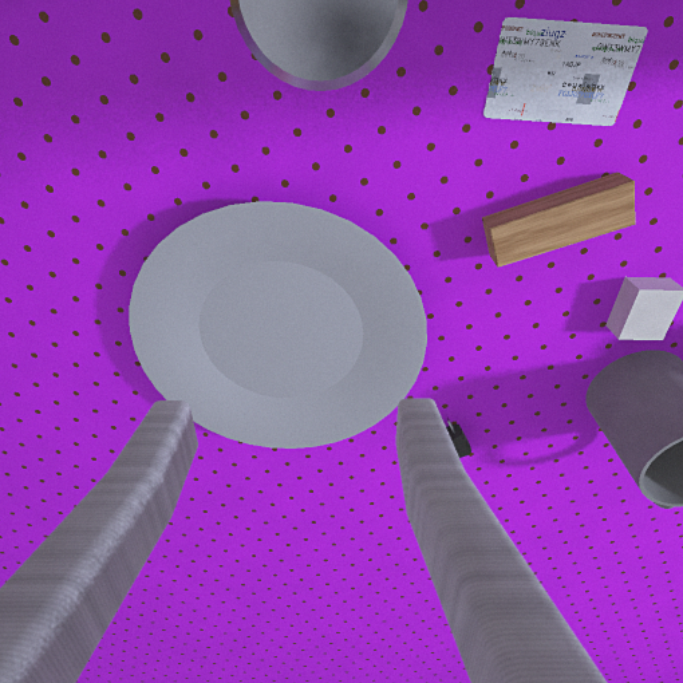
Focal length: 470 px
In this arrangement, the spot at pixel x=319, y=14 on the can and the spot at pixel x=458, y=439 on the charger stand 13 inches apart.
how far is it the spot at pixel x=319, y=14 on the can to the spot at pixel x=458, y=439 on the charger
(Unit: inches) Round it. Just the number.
13
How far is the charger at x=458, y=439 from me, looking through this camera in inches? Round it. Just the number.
16
